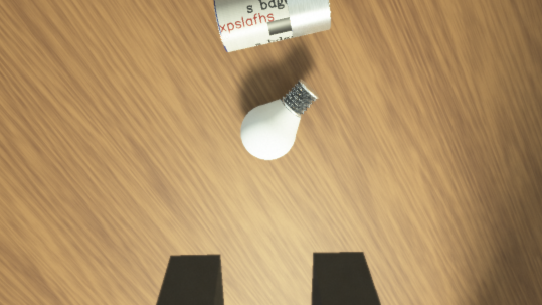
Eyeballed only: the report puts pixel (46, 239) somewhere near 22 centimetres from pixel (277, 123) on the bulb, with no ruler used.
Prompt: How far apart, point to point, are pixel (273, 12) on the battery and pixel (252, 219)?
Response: It's about 12.6 centimetres.

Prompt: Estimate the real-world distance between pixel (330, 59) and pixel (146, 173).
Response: Approximately 12.1 centimetres.

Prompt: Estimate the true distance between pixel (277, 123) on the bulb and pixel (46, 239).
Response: It comes to 16.6 centimetres.

